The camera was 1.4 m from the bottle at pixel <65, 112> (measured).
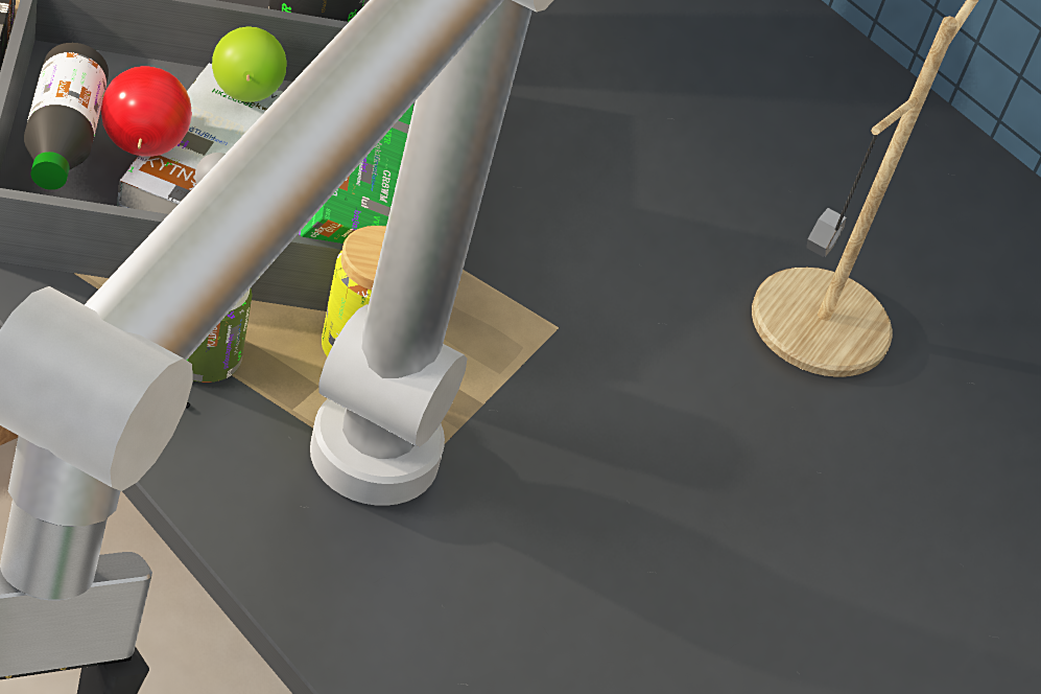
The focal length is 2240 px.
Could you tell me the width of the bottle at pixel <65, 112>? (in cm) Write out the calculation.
Distance from the camera = 140.0 cm (as stated)
Edge pixels: (31, 108), (96, 124)
Size in the image = √((96 - 31)² + (124 - 108)²) = 67 px
Real size = distance from the camera × size in the image / focal length = 140.0 × 67 / 2240 = 4.2 cm
